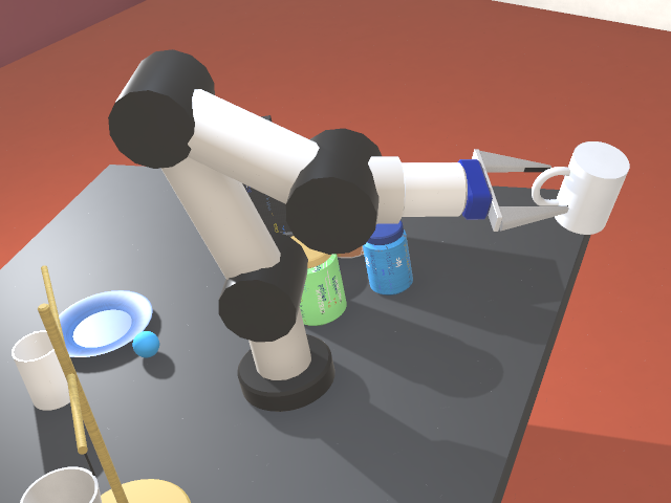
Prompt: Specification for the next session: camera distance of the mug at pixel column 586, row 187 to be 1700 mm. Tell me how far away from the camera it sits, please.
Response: ~1202 mm.

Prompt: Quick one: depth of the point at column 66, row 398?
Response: ~1499 mm.

